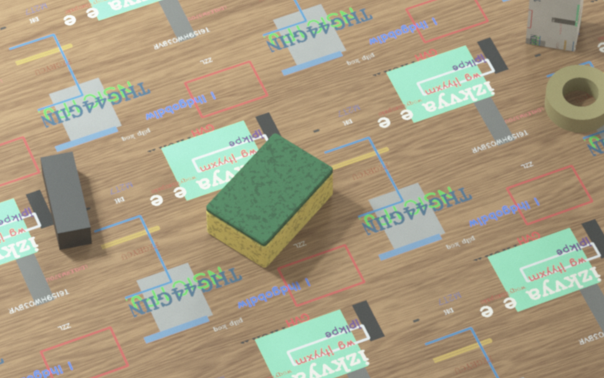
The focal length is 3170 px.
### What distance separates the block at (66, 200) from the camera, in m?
2.69 meters

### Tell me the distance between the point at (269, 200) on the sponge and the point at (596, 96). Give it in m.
0.32 meters

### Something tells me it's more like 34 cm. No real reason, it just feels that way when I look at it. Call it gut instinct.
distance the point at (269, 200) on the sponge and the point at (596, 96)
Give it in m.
0.32 meters

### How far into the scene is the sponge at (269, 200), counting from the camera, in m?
2.67 meters

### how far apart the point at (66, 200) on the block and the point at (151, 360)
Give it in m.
0.16 meters

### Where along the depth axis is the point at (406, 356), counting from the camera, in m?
2.63 meters

